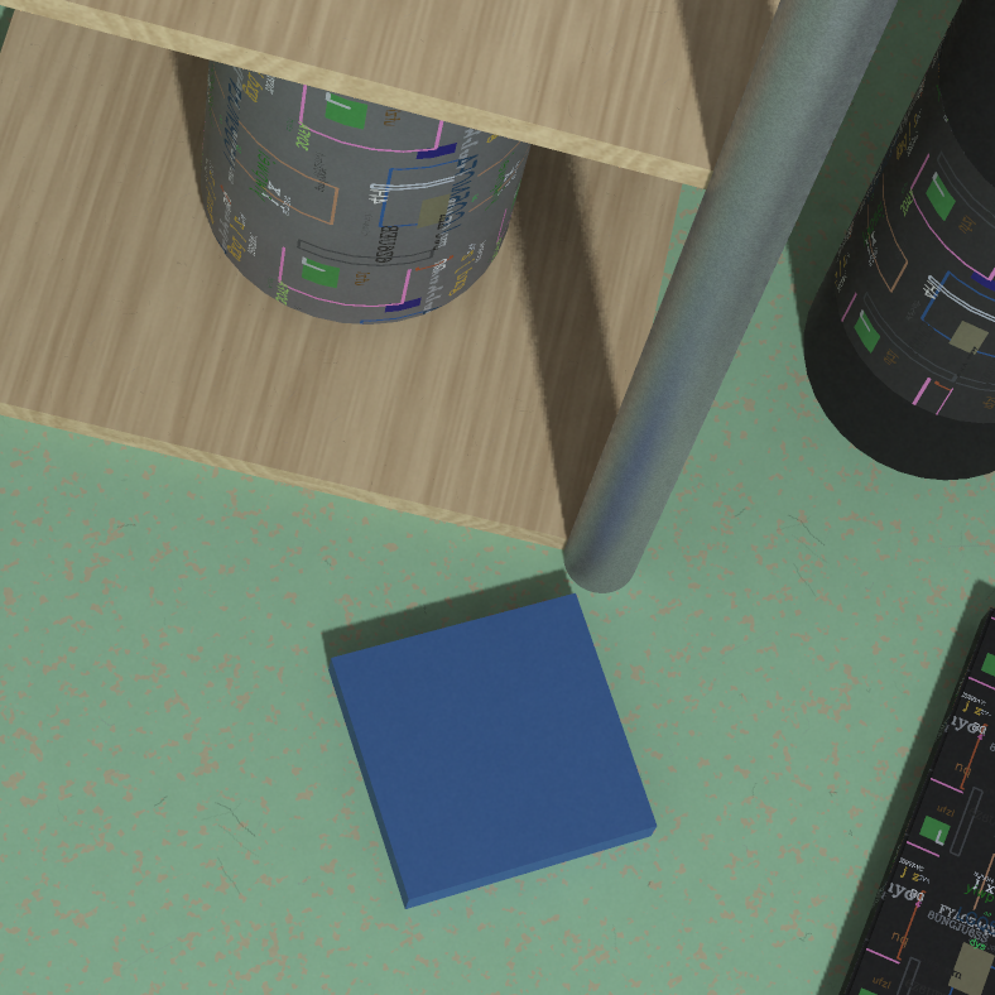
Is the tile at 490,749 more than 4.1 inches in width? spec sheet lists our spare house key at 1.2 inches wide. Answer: no
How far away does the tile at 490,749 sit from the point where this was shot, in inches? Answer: 30.2
